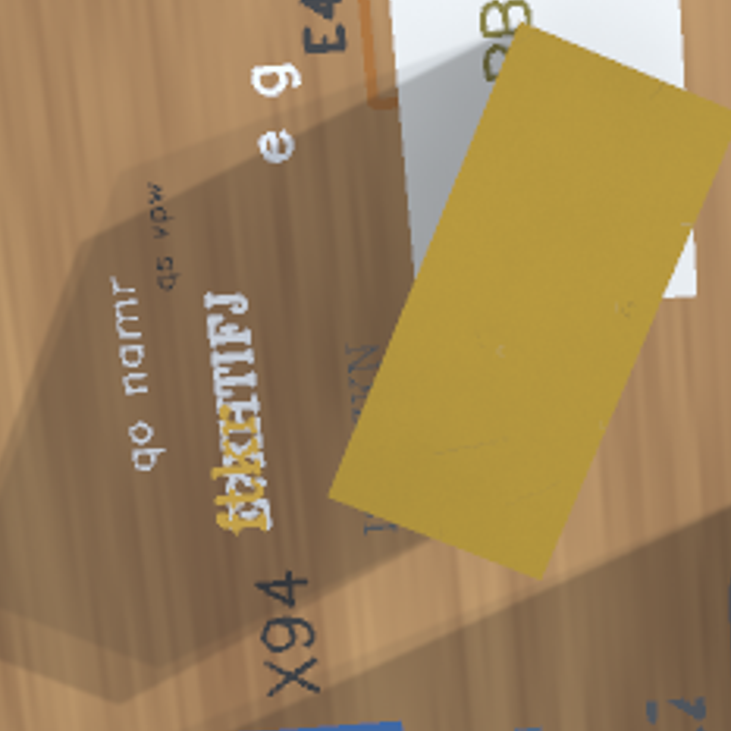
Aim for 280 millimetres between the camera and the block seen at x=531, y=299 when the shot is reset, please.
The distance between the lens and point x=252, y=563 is 327 millimetres.
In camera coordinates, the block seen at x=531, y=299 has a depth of 254 millimetres.
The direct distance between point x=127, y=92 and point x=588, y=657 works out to 142 millimetres.
